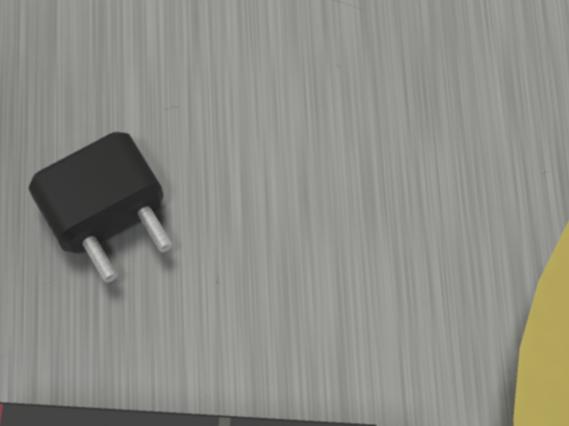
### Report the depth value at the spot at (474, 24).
~50.2 cm

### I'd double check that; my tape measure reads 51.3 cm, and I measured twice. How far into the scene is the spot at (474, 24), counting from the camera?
51.3 cm

